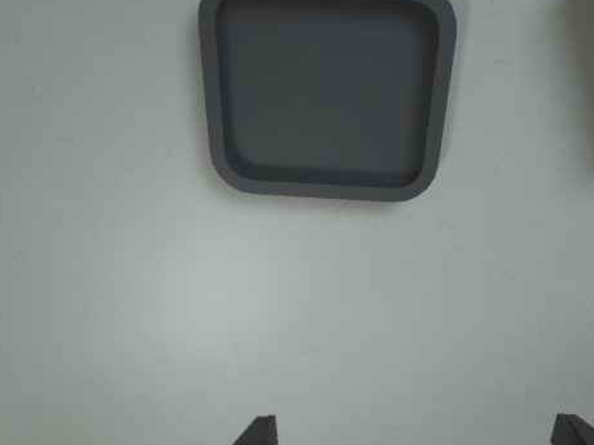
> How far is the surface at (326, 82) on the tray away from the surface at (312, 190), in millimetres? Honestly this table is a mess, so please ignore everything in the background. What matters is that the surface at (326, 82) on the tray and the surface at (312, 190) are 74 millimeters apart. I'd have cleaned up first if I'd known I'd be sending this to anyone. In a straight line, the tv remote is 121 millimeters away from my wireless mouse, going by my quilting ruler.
74
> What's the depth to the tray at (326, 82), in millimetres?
331
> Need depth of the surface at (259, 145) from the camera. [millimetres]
355
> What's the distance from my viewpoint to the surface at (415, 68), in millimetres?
319
